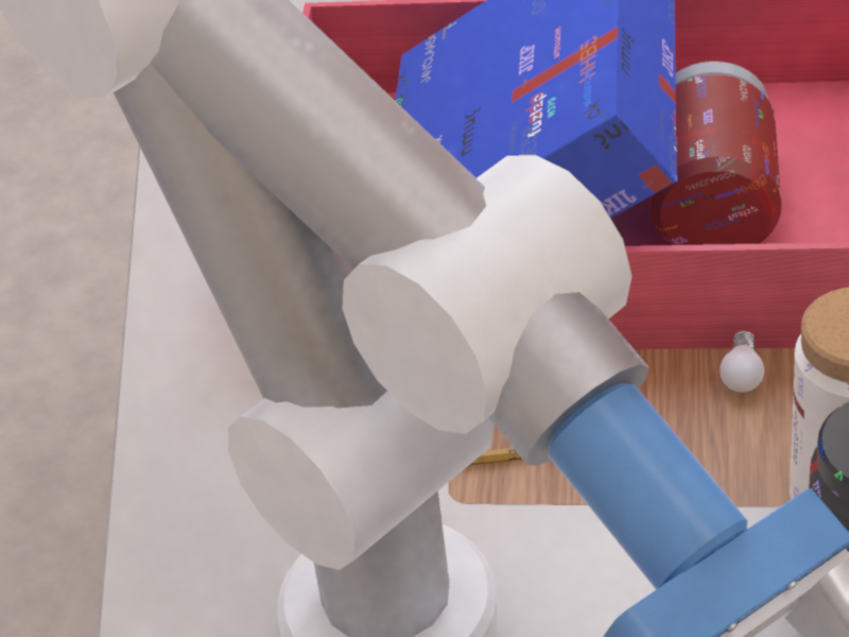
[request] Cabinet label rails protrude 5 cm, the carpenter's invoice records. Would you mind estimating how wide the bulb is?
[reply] 2 cm
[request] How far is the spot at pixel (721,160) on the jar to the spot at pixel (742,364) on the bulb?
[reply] 13 cm
